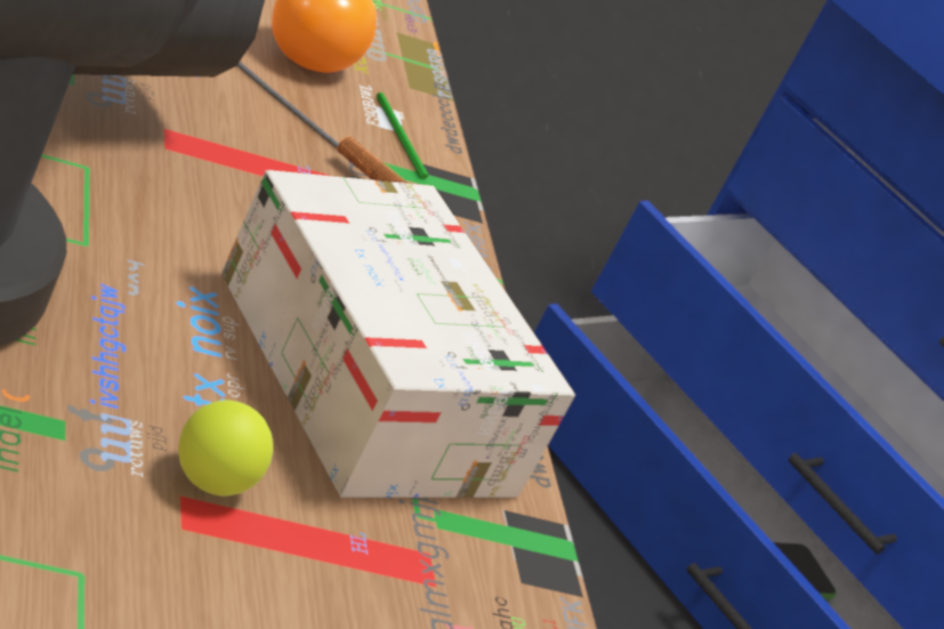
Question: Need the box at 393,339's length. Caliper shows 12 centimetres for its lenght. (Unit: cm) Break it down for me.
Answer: Actual span ≈ 12.0 cm (given)
There's nothing to calculate: the length is 12.0 cm.
